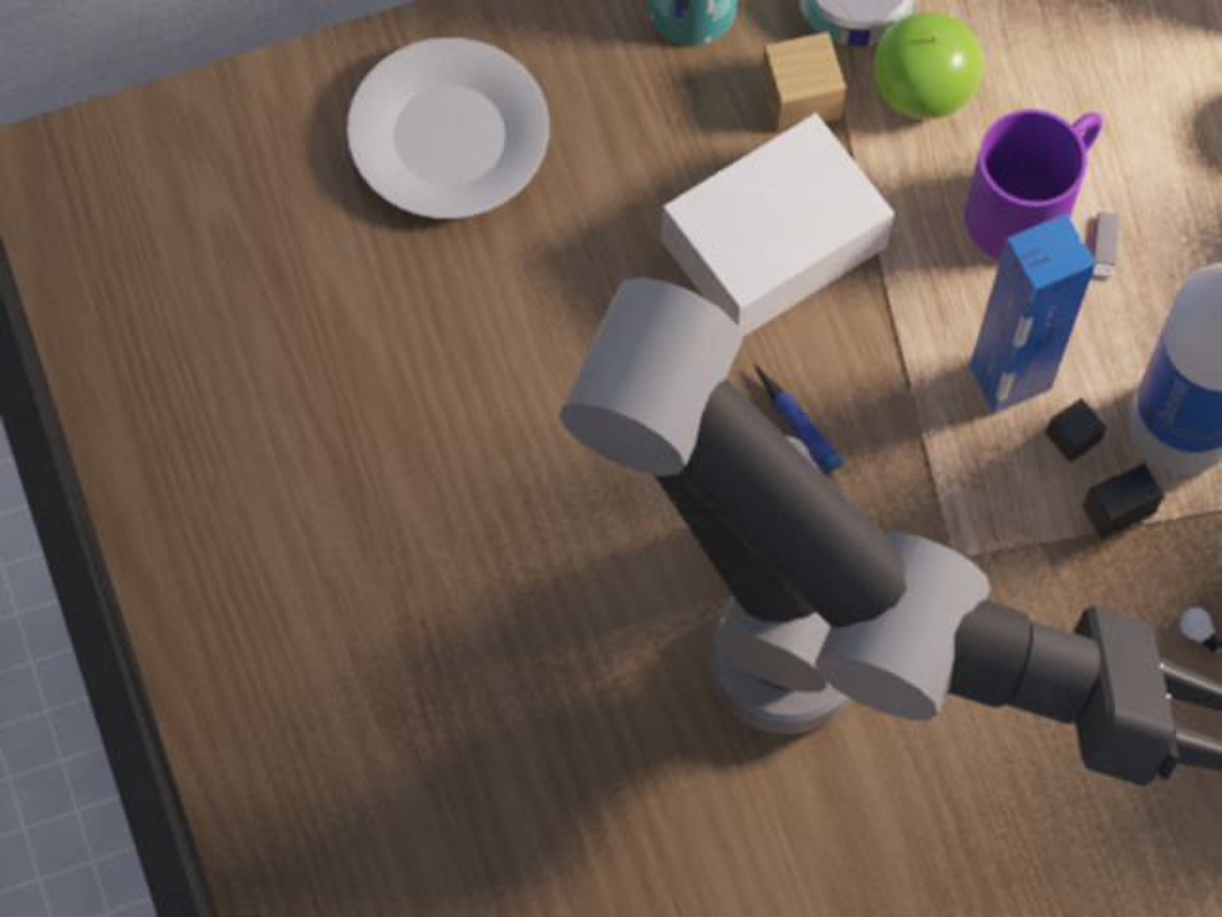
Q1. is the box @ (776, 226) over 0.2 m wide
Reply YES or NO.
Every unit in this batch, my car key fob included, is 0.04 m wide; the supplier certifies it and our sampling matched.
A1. NO

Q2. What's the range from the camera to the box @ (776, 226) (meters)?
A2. around 2.35 m

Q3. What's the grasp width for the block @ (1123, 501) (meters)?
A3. around 0.03 m

